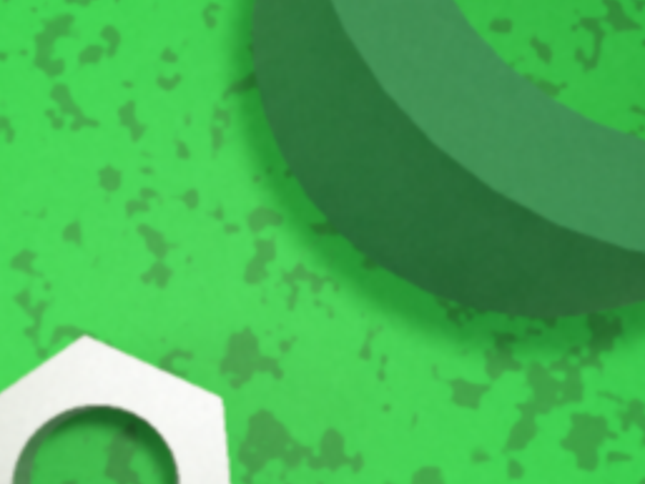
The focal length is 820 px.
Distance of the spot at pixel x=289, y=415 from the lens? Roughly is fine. 14 centimetres.
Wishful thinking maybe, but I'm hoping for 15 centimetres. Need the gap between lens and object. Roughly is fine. 14 centimetres.
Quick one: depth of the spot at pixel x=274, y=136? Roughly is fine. 15 centimetres.
